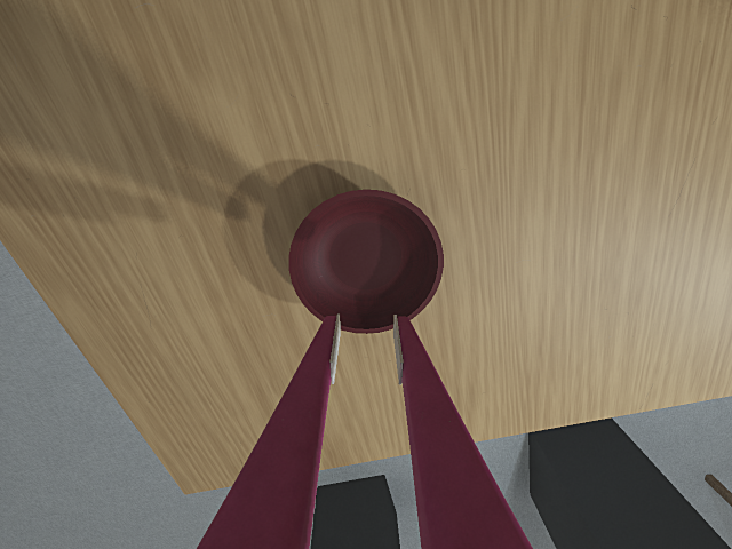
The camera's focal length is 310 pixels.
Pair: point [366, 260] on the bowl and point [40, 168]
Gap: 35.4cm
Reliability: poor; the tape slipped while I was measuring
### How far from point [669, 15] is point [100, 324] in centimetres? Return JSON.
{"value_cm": 34.2}

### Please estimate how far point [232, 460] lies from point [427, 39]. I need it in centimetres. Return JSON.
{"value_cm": 30.6}

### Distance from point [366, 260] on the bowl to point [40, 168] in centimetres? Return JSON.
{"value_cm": 17.3}

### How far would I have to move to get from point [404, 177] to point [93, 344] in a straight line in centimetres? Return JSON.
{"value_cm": 22.1}

